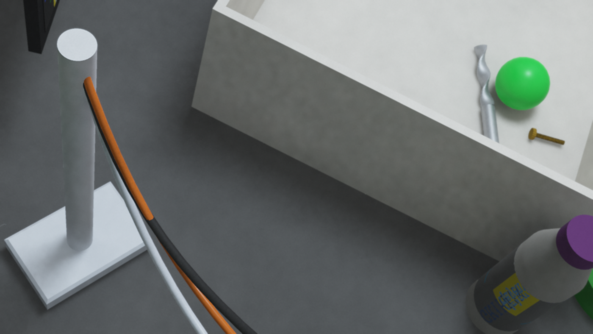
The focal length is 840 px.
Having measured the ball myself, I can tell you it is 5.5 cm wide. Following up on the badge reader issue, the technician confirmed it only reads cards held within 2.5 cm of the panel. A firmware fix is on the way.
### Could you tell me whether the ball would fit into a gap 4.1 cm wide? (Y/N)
N

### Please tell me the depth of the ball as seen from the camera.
roughly 86.6 cm

